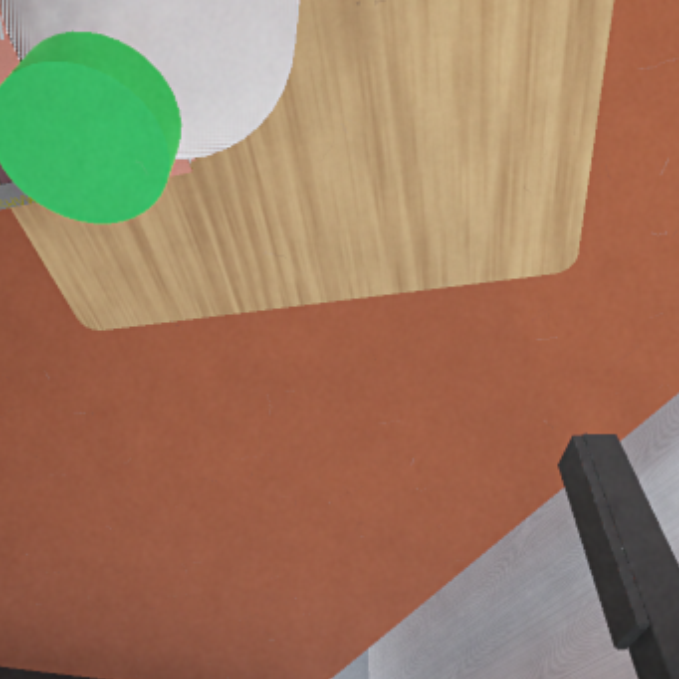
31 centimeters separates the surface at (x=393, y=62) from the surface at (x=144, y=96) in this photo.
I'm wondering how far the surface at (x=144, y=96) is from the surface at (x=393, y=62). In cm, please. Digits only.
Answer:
31
